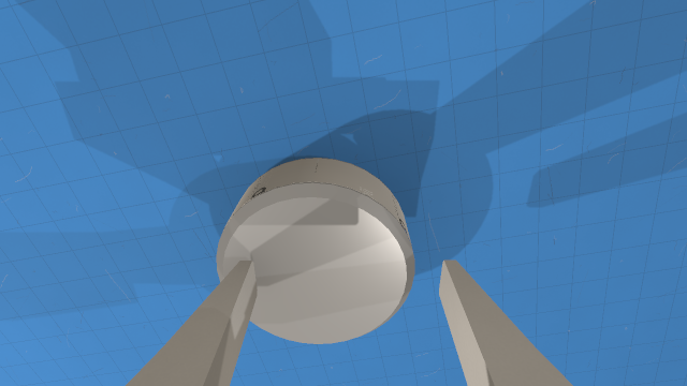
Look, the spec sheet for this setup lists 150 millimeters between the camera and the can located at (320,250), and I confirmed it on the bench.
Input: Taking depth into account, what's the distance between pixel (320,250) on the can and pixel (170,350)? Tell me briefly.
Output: I get 63 millimeters.
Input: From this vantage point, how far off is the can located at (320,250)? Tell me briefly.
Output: 150 millimeters.
